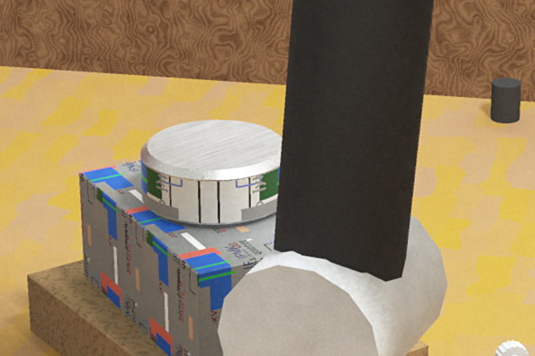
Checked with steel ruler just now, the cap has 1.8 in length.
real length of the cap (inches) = 1.8
